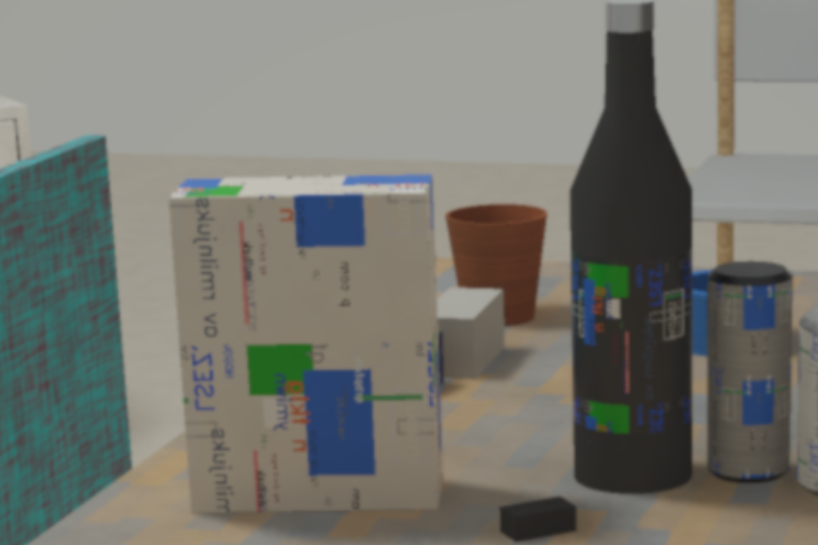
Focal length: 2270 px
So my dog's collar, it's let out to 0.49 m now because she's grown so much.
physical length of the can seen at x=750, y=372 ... 0.14 m
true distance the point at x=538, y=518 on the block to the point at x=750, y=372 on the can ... 0.17 m
